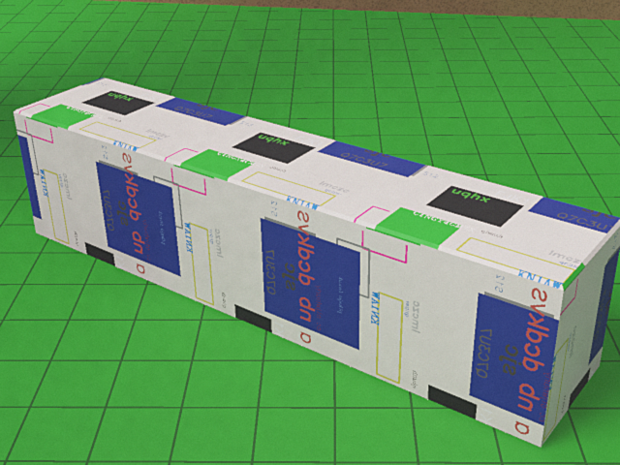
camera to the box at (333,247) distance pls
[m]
Depth: 0.232 m.

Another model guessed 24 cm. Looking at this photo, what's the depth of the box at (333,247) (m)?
Estimated at 0.232 m.

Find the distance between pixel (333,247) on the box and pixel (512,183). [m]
Approximately 0.136 m.

